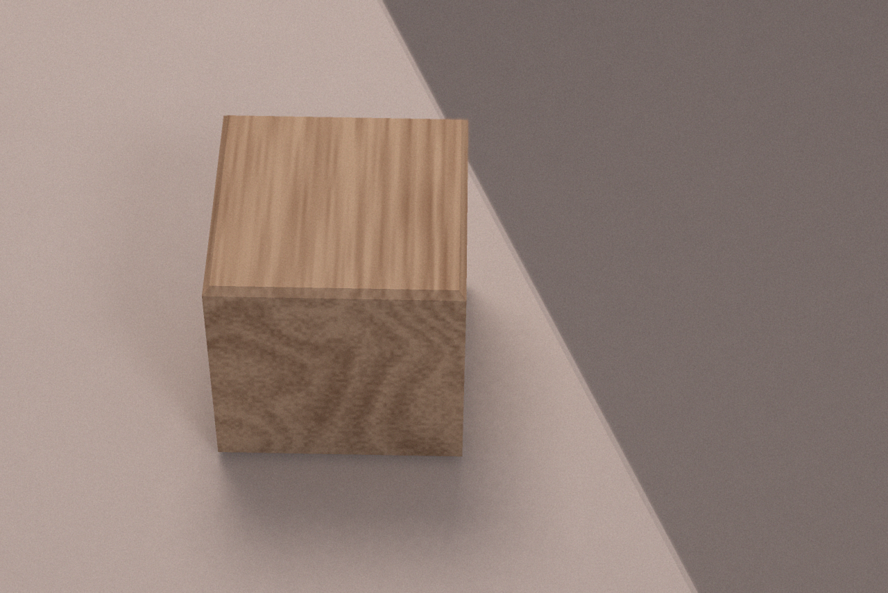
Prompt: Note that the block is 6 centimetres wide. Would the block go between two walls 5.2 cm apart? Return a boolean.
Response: false

